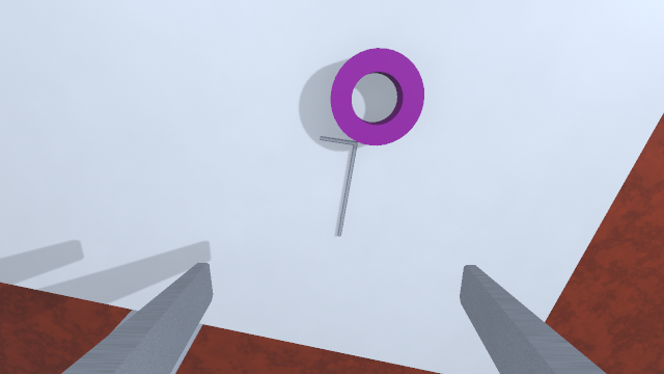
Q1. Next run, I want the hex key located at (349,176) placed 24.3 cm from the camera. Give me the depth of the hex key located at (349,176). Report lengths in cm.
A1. 22.3 cm

